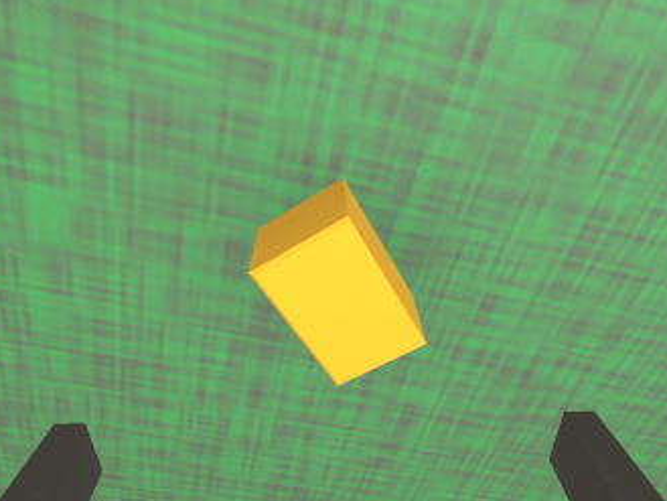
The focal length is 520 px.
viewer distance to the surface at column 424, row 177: 14.9 centimetres
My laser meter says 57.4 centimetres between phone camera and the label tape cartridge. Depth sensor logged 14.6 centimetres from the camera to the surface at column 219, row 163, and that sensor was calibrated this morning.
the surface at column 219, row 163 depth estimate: 14.6 centimetres
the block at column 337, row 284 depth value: 12.9 centimetres
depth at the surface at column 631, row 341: 17.5 centimetres
